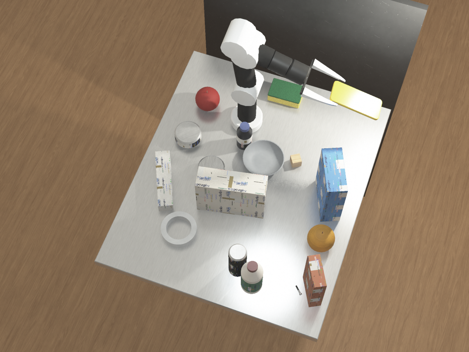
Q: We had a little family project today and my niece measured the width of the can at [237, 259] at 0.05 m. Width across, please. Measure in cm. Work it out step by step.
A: True size = 5.0 cm (from the question)
No estimate is needed, so the answer is 5.0 cm.
